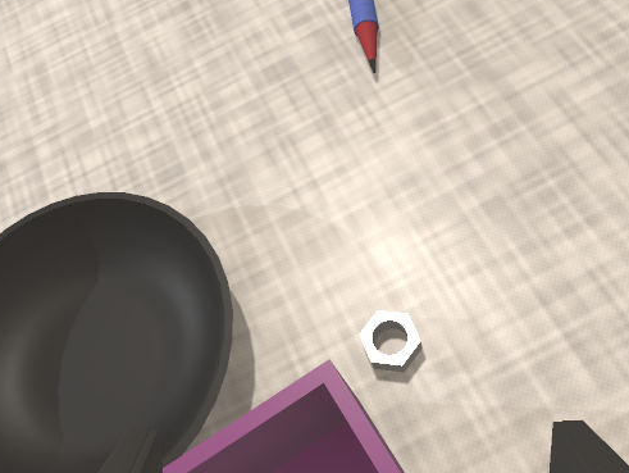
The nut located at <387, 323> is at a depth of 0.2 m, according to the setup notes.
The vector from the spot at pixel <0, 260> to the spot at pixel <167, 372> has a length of 0.07 m.
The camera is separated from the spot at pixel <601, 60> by 0.23 m.
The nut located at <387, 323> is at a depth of 0.2 m.
